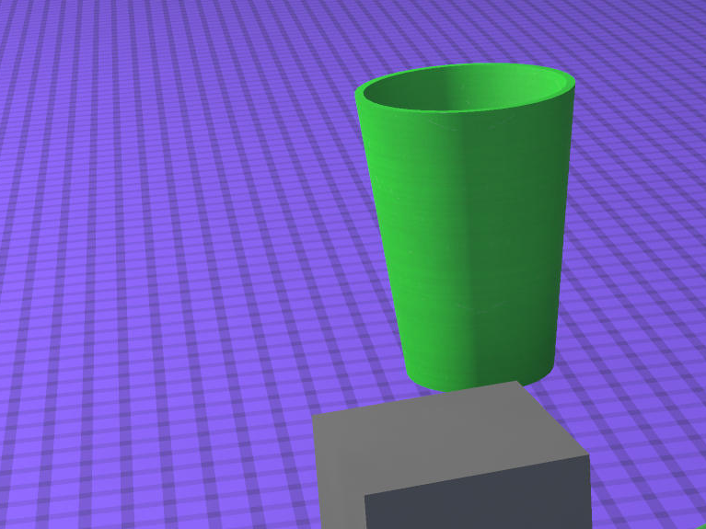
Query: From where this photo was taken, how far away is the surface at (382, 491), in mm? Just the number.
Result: 456
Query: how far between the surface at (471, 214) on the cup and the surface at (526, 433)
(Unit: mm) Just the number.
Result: 158
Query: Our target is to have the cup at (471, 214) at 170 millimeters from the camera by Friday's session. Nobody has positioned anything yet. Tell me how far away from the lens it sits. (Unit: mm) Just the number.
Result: 628
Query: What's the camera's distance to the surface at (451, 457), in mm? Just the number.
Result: 472
